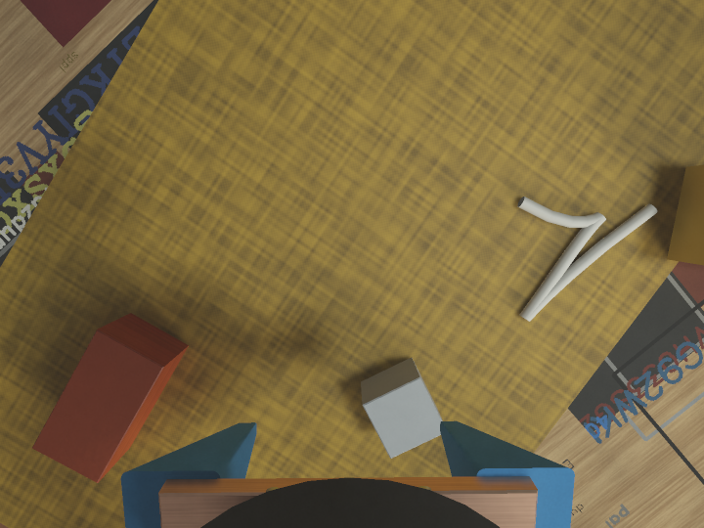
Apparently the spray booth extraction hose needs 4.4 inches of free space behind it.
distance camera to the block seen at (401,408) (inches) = 9.1
